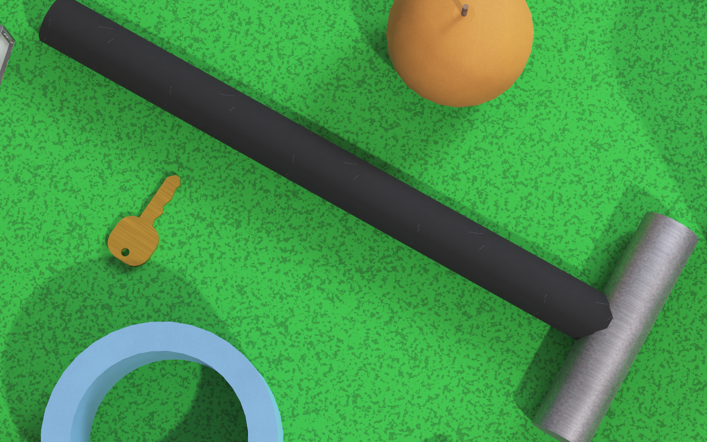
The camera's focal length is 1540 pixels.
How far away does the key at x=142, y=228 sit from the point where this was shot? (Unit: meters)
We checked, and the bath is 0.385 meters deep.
Around 0.716 meters
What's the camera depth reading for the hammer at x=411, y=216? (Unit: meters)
Around 0.694 meters
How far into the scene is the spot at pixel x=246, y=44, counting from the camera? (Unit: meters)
Around 0.734 meters
